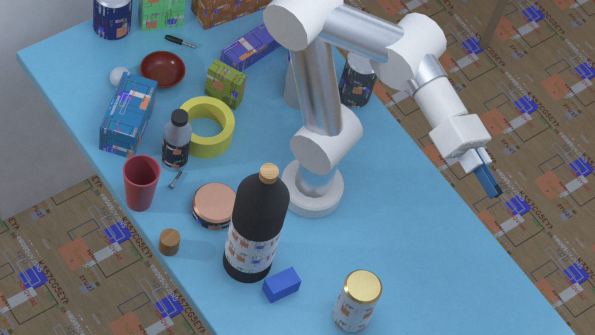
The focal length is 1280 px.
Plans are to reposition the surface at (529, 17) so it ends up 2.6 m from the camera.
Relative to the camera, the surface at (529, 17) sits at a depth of 3.8 m.
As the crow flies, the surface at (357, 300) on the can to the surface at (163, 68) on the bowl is 0.64 m.
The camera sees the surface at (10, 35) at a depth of 2.61 m.
